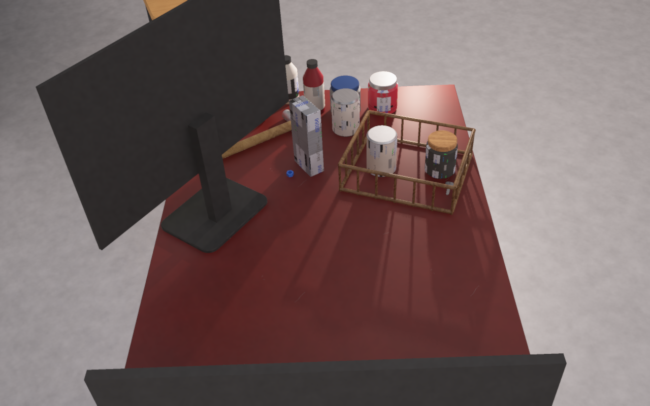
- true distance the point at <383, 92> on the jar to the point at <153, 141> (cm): 72
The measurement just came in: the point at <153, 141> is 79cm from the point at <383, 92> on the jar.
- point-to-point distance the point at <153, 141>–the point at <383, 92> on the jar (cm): 79
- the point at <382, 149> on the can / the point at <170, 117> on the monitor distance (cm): 58
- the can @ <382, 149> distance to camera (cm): 178
